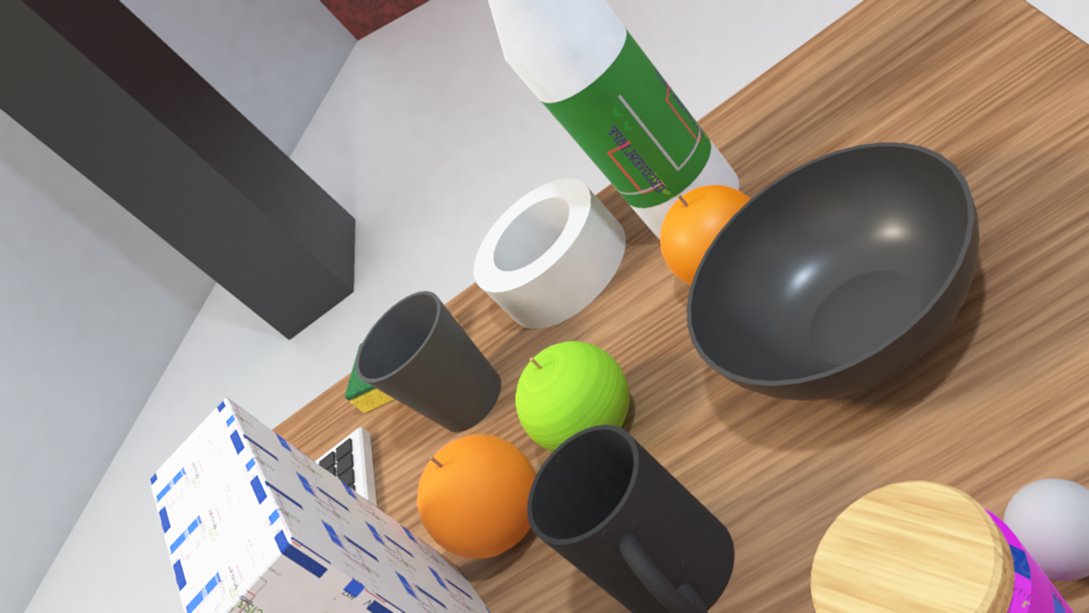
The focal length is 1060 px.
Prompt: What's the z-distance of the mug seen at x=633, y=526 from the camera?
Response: About 52.6 cm.

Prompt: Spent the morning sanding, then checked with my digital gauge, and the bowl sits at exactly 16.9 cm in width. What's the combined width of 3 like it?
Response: 50.7 cm.

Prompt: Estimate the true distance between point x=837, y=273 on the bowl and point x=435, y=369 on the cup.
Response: About 28.8 cm.

